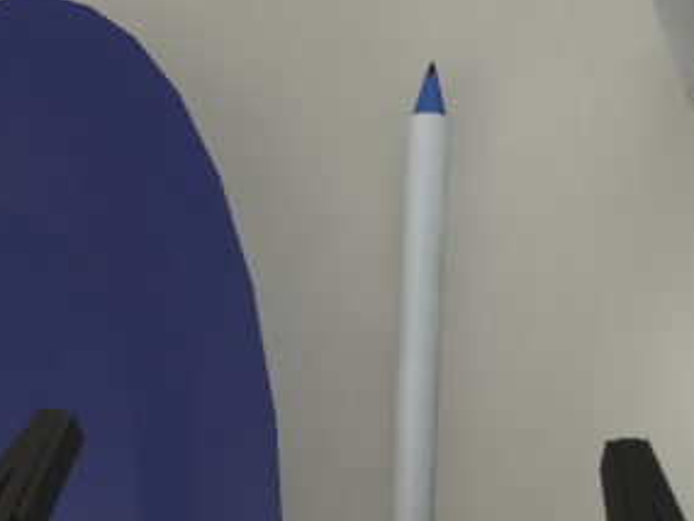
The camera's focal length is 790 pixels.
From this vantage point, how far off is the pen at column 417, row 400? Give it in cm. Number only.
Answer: 12.1
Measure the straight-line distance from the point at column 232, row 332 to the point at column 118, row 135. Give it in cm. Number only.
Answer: 5.6
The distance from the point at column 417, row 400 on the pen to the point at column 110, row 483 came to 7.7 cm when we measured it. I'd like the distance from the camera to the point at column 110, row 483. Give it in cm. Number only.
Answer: 15.9
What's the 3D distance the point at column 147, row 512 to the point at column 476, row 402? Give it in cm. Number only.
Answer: 7.3
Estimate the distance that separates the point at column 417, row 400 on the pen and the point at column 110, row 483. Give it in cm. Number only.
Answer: 7.7
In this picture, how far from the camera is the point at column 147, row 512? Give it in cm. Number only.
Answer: 15.1
